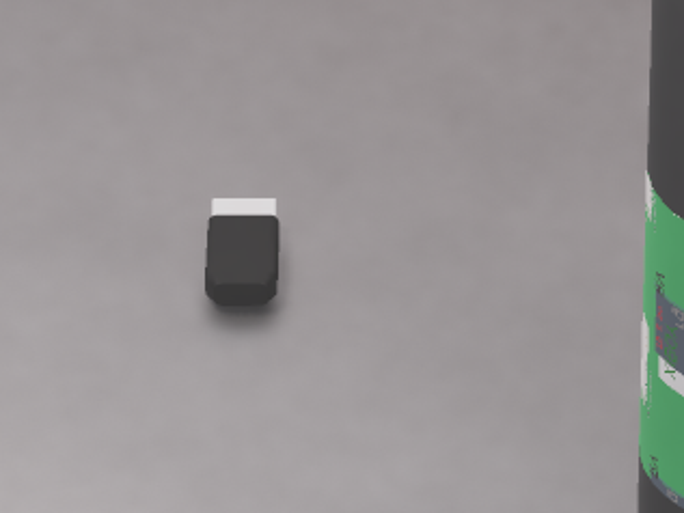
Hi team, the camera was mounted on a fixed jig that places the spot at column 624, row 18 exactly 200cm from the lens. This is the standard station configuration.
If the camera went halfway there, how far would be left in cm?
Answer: 100cm
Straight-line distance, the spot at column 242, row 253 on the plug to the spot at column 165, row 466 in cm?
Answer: 11cm
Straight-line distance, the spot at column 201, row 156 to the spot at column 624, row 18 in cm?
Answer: 19cm
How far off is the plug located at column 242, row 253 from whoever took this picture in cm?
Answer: 186cm
